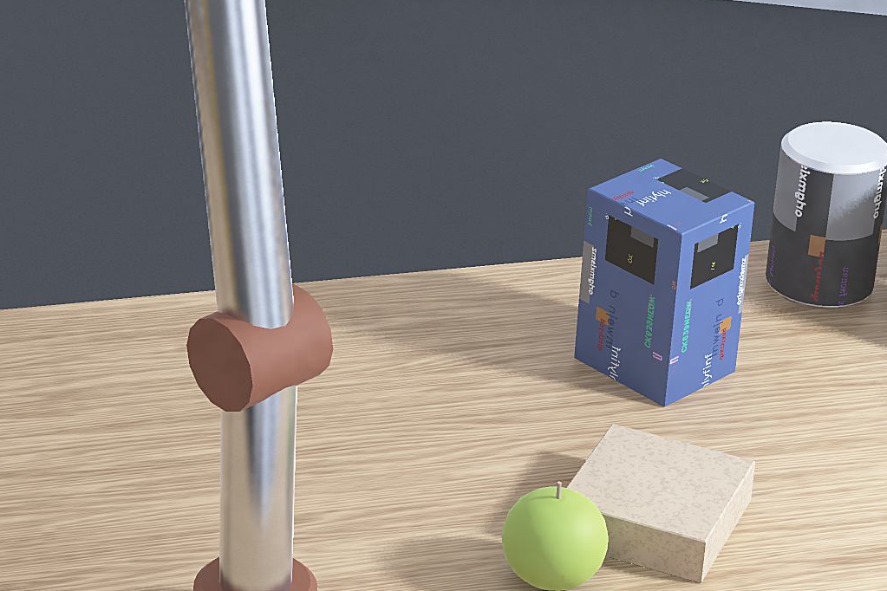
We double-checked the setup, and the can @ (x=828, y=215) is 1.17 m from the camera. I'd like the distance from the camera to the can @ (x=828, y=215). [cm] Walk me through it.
Distance from the camera = 117.0 cm (your figure)
No estimate is needed, so the answer is 117.0 cm.
